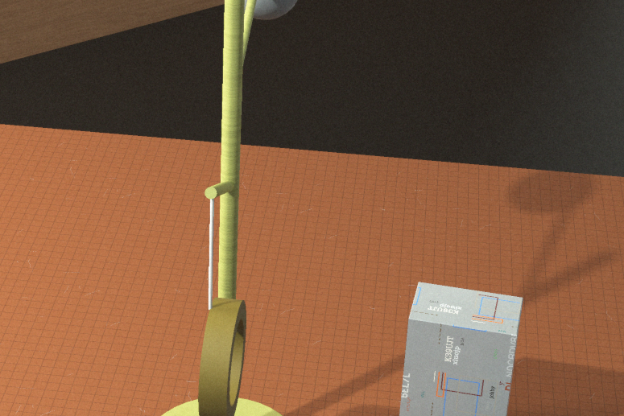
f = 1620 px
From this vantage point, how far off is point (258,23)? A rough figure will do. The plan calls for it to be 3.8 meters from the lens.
4.1 meters

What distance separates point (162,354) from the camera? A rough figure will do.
1.7 meters

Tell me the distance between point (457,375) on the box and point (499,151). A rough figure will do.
2.1 meters

